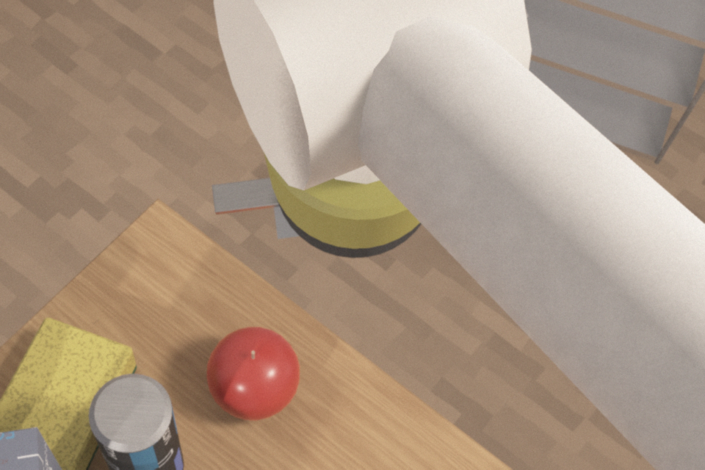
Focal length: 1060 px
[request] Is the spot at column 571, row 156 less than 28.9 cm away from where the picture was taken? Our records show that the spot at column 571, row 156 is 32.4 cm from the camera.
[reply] no
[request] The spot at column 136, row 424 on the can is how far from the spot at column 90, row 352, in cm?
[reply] 18.8 cm
